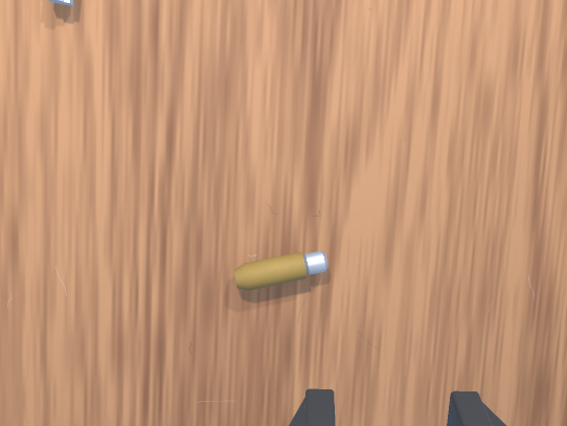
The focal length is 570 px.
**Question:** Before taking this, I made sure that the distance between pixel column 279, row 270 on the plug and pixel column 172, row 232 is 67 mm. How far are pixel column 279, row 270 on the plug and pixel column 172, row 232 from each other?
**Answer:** Straight line: 67 mm.

